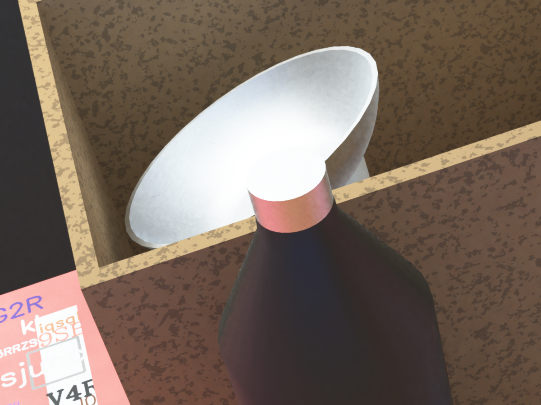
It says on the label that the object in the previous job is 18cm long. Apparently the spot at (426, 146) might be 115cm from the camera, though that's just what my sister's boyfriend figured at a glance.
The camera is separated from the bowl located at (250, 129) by 83cm.
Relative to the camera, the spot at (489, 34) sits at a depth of 91cm.
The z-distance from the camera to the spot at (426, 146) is 96cm.
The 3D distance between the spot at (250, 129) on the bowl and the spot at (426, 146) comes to 18cm.
